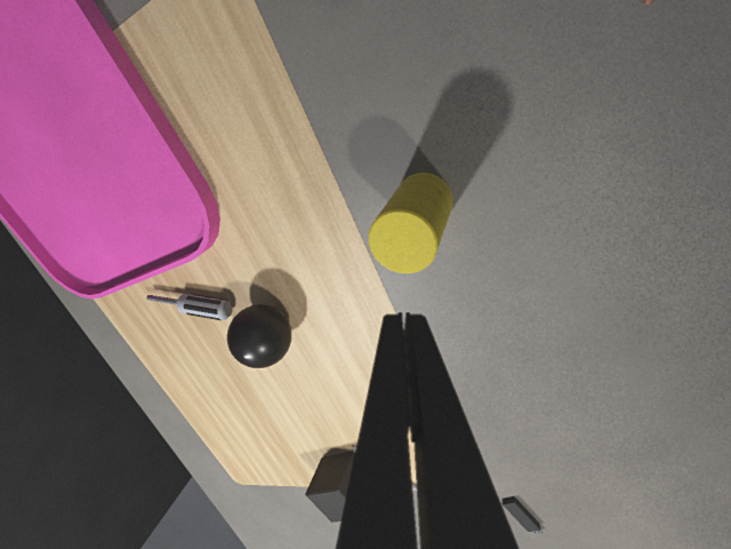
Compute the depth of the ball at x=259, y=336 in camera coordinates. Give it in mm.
The ball at x=259, y=336 is at a depth of 278 millimetres.

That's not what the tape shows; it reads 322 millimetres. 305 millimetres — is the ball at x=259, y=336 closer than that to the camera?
no

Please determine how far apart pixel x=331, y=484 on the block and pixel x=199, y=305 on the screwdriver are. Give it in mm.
Straight-line distance, pixel x=331, y=484 on the block to pixel x=199, y=305 on the screwdriver: 217 millimetres.

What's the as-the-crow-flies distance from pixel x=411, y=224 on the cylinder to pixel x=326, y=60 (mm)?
In the real scene, pixel x=411, y=224 on the cylinder and pixel x=326, y=60 are separated by 118 millimetres, point to point.

